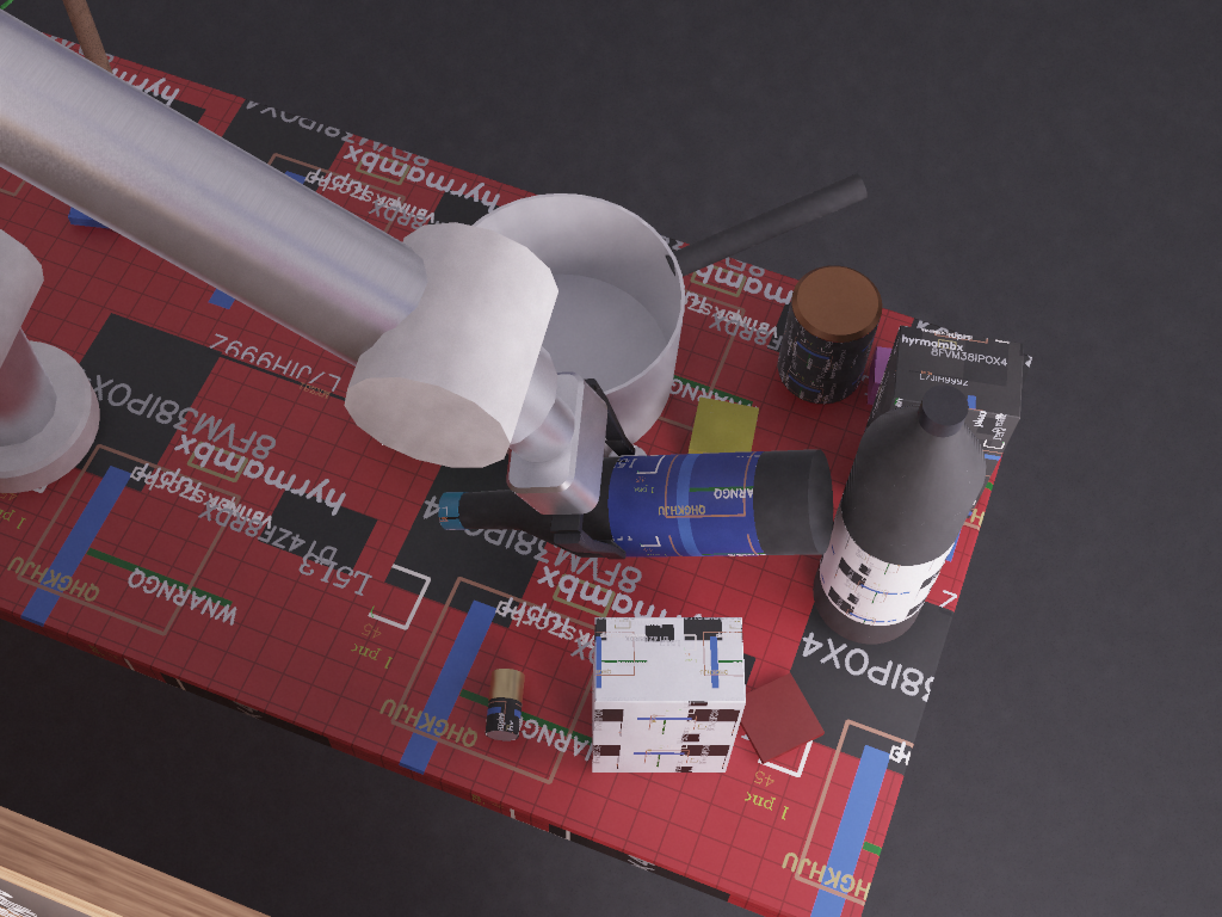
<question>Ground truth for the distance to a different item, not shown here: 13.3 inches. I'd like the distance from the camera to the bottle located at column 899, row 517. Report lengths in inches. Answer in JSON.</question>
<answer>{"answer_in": 43.2}</answer>
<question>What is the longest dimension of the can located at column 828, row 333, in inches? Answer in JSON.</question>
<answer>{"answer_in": 4.8}</answer>
